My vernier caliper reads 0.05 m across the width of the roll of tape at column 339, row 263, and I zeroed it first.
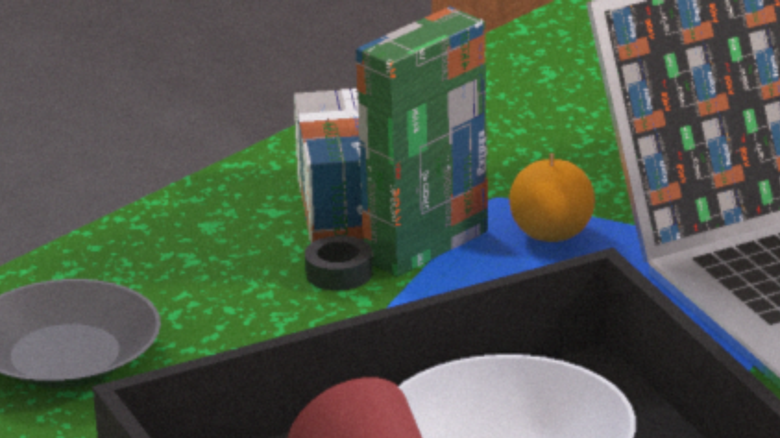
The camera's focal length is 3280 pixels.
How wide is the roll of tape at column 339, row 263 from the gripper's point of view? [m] 0.05 m.
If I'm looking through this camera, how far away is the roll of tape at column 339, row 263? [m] About 2.53 m.
